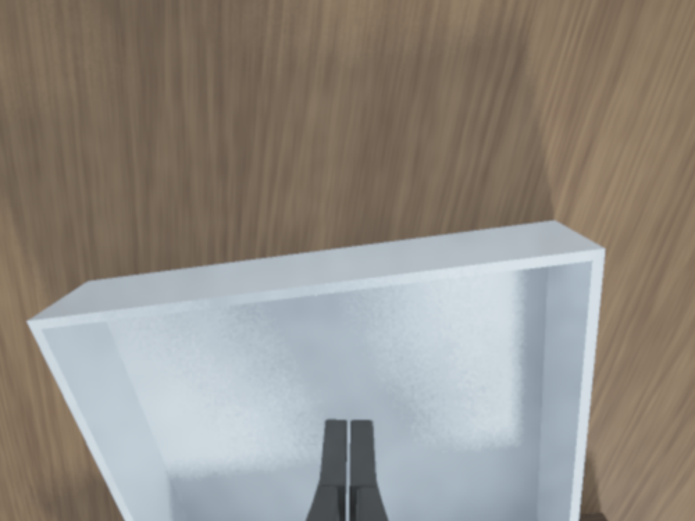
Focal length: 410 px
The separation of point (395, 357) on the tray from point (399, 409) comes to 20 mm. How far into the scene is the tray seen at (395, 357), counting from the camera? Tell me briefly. Depth: 127 mm.
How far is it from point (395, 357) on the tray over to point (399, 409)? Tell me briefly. According to the information above, 20 mm.
